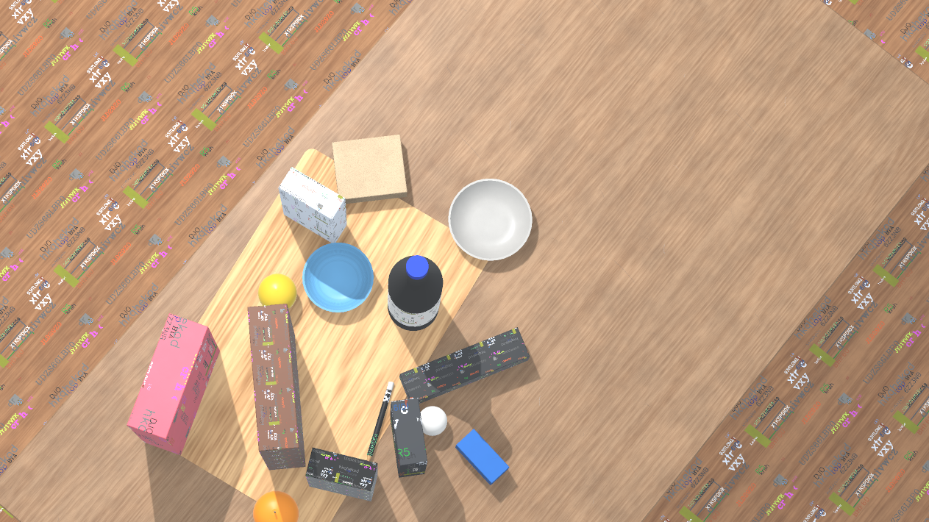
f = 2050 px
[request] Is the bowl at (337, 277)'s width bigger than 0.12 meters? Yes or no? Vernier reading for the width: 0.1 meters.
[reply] No.
